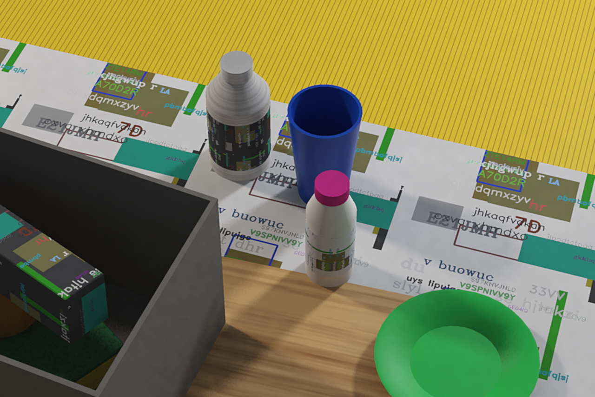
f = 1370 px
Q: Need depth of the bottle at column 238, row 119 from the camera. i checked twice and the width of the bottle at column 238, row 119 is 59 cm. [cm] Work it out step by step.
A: 59 cm can't be right, so I'll go by the picture.
Physical size ~ 5.9 cm
Edges: (207, 116), (270, 115)
Size in pixels = sqrt((270 - 207)**2 + (116 - 115)**2) = 63 px
Depth = focal length * physical size / size in pixels = 1370 * 5.9 / 63 = 128.3 cm
